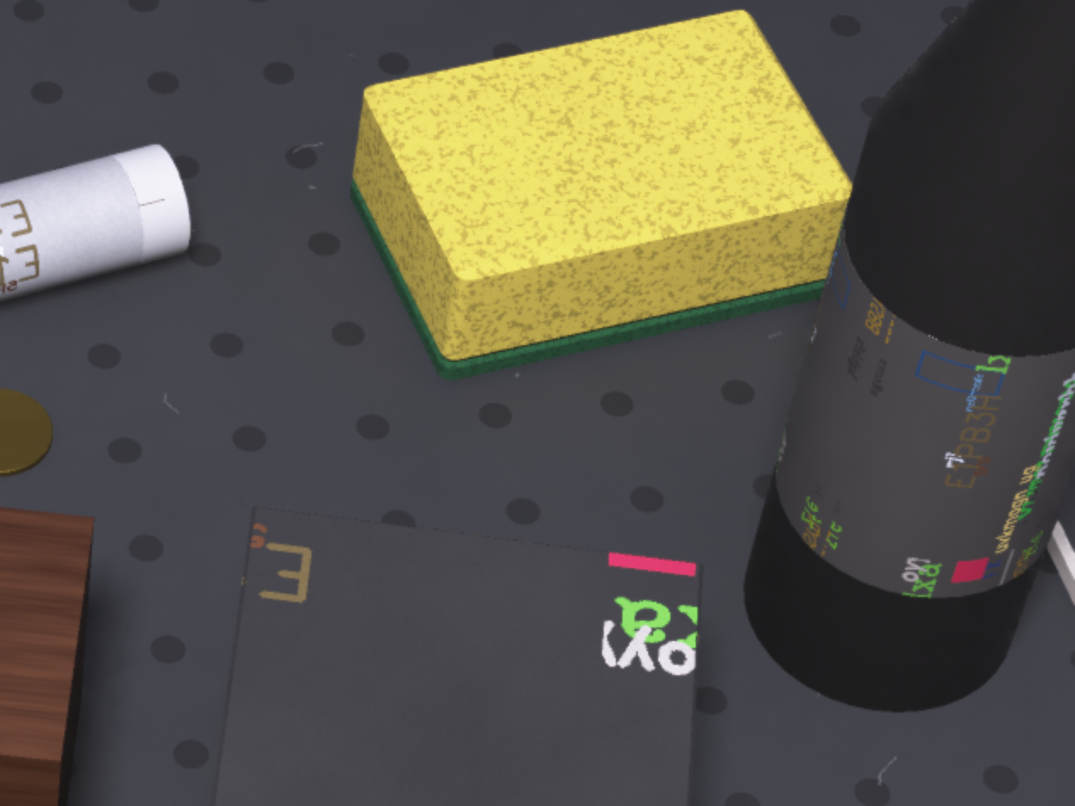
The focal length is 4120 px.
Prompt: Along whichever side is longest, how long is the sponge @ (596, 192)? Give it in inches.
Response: 4.2

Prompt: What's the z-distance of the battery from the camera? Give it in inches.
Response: 36.9

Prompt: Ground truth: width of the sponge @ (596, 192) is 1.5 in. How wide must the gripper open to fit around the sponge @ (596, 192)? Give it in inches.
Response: 1.5

